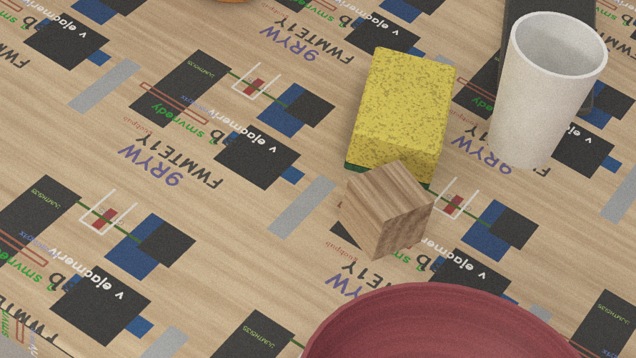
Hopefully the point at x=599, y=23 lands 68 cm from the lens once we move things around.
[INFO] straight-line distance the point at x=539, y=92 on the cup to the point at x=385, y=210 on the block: 14.1 cm.
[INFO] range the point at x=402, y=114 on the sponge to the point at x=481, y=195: 8.1 cm.
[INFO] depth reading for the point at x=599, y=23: 115.5 cm.
